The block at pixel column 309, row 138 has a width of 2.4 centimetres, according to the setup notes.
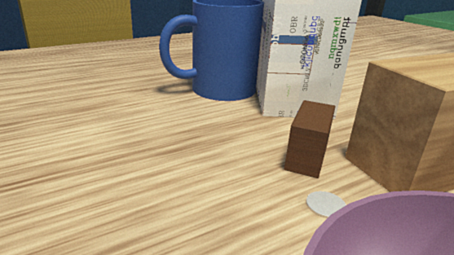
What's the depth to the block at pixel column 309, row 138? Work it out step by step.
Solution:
Physical span = 2.4 cm, as given
Edge pixels: (289, 134), (327, 142)
Span in the image = sqrt((327 - 289)^2 + (142 - 134)^2) = 39 px
Focal length ≈ 340 px
Depth = focal length * physical span / span in the image = 340 * 2.4 / 39 = 20.9 cm
